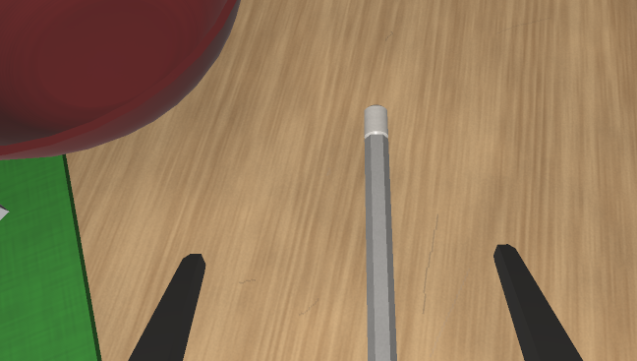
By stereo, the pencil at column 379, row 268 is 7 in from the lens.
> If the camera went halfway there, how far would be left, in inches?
3.5 in.
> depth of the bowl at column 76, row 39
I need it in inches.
9.7 in.
